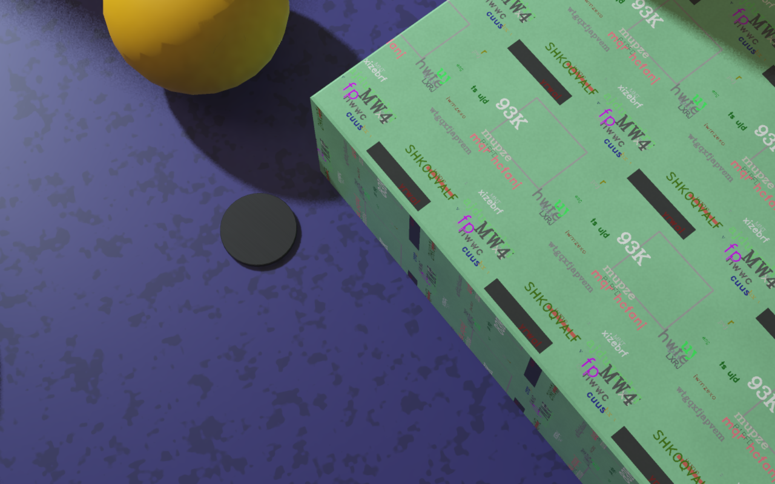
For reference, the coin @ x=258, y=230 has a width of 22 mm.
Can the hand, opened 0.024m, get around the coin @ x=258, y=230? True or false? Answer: True
